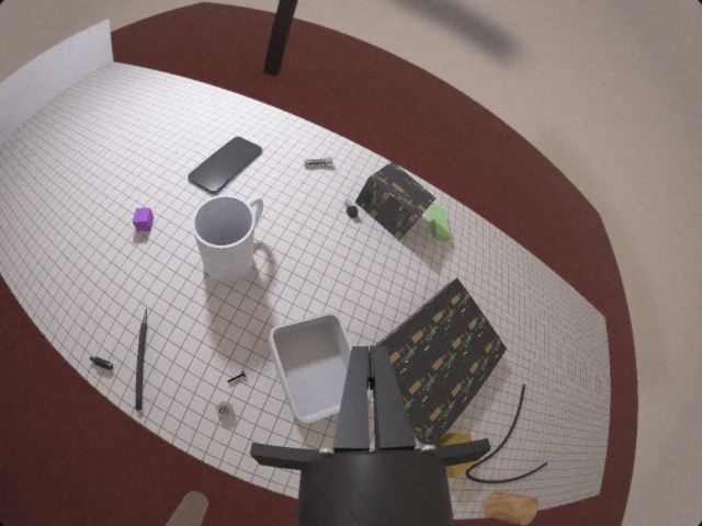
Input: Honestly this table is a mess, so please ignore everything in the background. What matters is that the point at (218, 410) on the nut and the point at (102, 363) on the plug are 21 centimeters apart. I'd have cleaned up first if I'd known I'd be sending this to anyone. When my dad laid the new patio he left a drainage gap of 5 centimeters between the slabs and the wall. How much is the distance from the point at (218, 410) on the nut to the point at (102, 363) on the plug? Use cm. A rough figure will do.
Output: 21 centimeters
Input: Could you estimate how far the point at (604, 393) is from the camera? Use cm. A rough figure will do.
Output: approx. 65 centimeters
